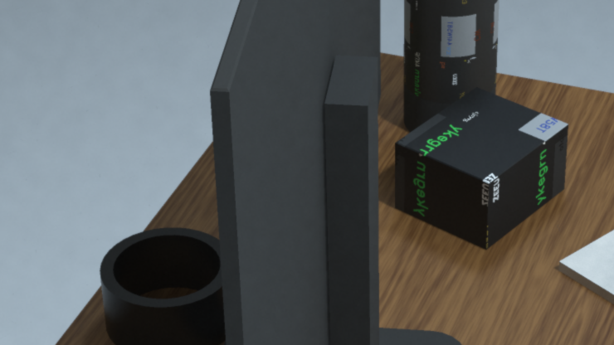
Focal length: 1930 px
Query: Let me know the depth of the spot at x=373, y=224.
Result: Approximately 1183 mm.
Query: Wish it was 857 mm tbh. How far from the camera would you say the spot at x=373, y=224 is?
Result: Approximately 1183 mm.
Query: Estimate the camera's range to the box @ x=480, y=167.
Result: Approximately 1439 mm.
